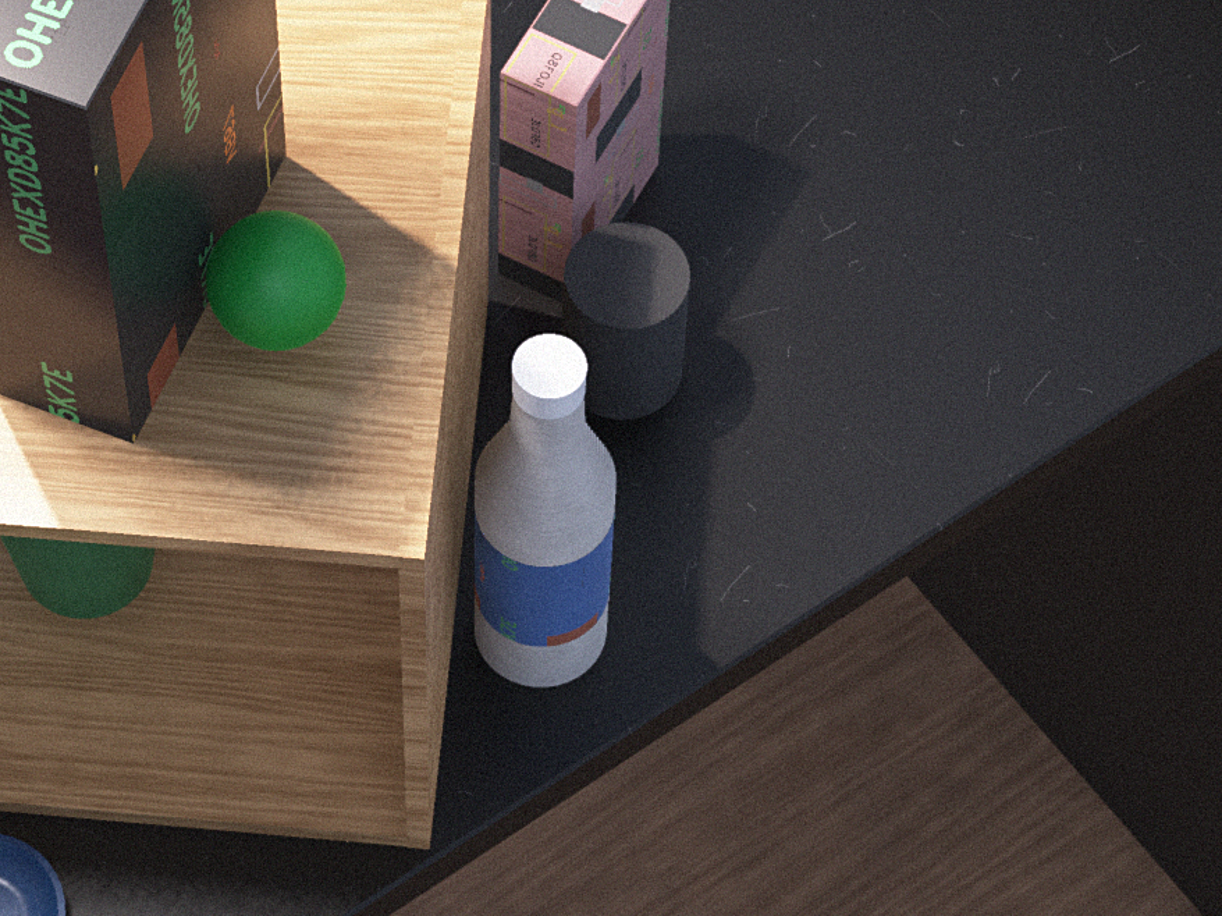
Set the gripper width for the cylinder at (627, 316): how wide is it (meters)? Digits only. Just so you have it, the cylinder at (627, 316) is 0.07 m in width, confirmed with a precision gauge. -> 0.07
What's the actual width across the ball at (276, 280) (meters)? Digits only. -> 0.07
